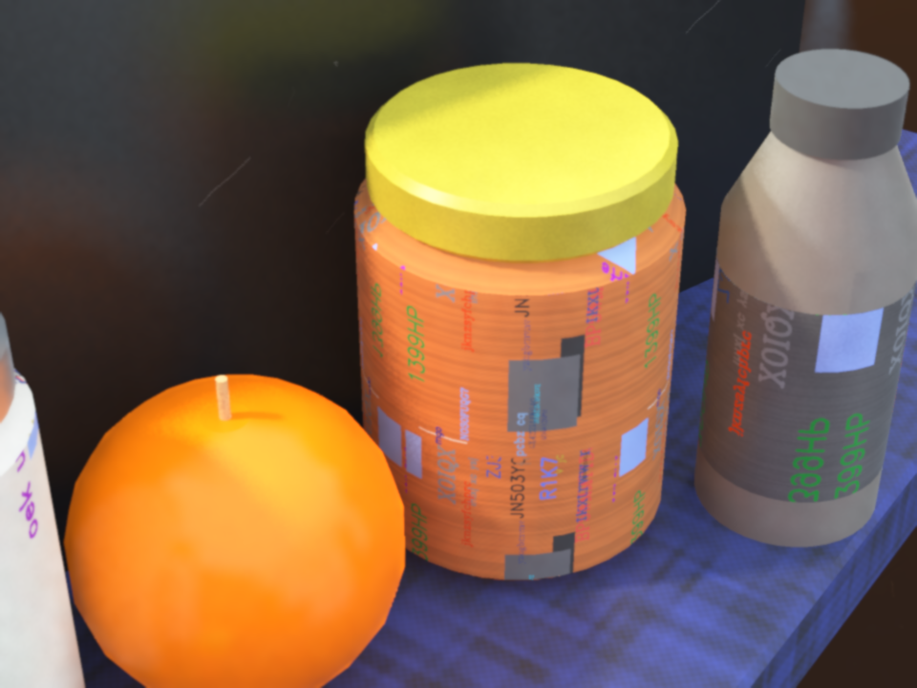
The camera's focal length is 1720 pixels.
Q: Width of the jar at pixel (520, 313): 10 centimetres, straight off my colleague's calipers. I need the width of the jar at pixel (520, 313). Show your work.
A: Actual span ≈ 10.0 cm (given)
There's nothing to calculate: the width is 10.0 cm.
